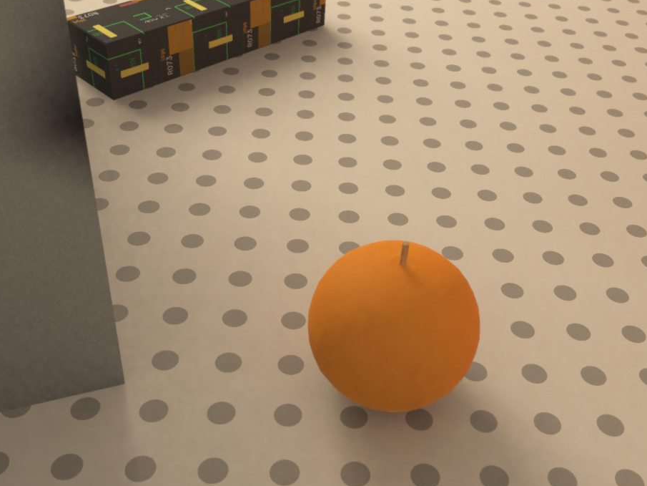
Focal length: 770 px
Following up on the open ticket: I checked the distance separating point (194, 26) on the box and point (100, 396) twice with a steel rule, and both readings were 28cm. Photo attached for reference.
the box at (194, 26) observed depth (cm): 50.5
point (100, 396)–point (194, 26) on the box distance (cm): 28
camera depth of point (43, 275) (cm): 26.9
